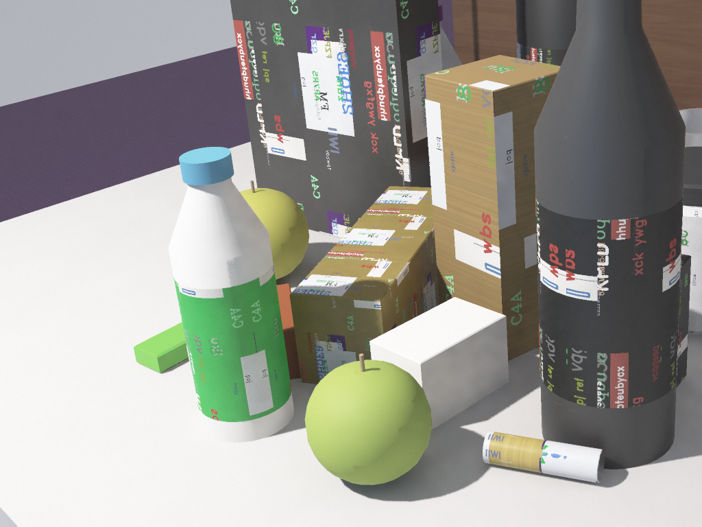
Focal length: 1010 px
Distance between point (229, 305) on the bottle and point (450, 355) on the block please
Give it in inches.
roughly 5.4 inches
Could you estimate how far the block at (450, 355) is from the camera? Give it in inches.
roughly 24.1 inches
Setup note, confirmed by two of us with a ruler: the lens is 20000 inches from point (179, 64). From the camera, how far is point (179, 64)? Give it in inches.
Roughly 218.2 inches. The 20000 inches figure must have the wrong number or unit.
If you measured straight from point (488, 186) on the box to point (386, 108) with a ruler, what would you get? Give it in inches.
roughly 7.9 inches
